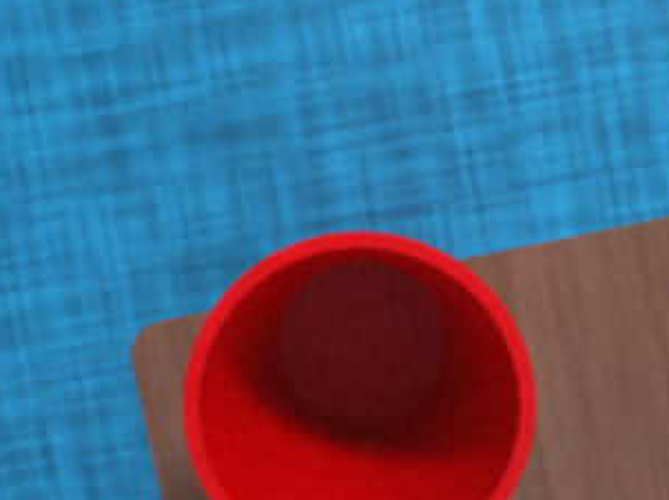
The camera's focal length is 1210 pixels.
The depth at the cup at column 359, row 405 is 0.307 metres.
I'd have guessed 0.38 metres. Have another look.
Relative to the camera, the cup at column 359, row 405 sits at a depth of 0.307 metres.
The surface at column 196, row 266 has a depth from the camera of 0.31 metres.
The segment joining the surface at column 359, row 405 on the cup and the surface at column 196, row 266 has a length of 0.054 metres.
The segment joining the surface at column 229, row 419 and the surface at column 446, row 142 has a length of 0.095 metres.
